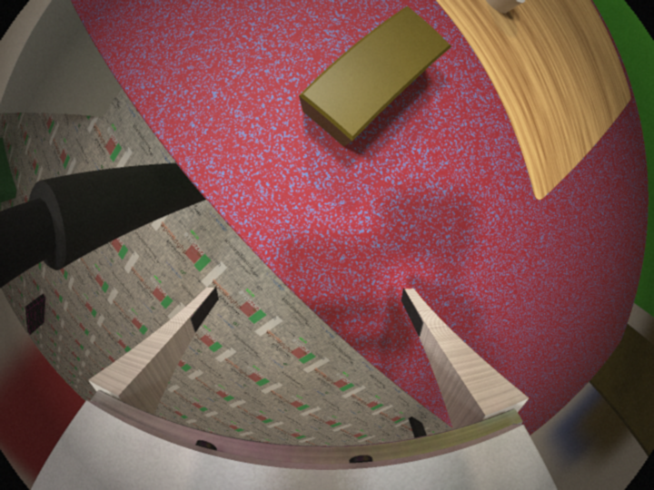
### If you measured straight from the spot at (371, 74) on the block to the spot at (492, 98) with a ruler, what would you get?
approx. 108 mm

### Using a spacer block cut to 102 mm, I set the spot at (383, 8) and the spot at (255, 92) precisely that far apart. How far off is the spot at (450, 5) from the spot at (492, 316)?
approx. 261 mm

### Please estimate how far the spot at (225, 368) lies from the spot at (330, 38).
approx. 1529 mm

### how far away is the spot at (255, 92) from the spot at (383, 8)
102 mm

